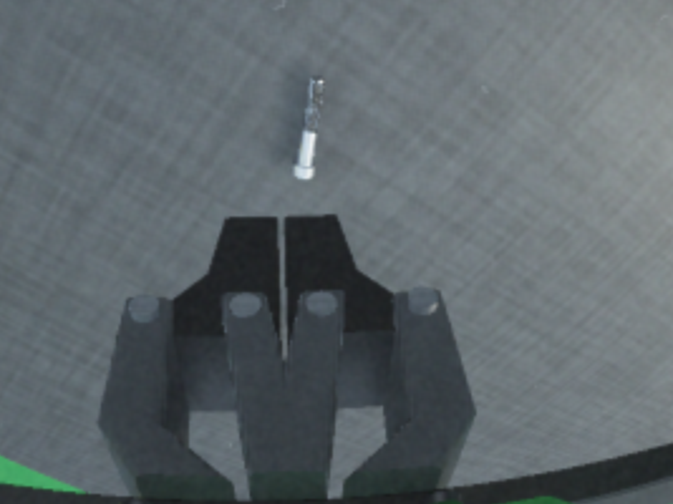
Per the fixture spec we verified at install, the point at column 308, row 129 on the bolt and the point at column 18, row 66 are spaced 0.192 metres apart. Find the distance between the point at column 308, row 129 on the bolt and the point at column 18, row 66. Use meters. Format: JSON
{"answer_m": 0.192}
